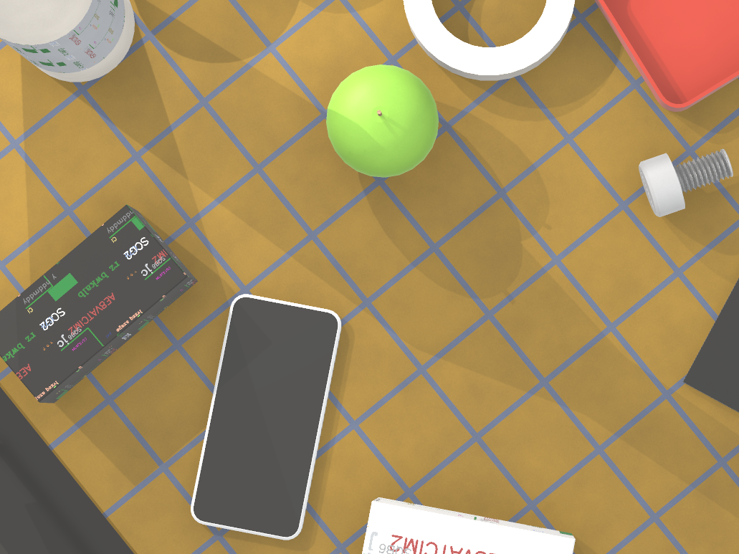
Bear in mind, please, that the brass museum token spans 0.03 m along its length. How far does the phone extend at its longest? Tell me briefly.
Around 0.15 m long.
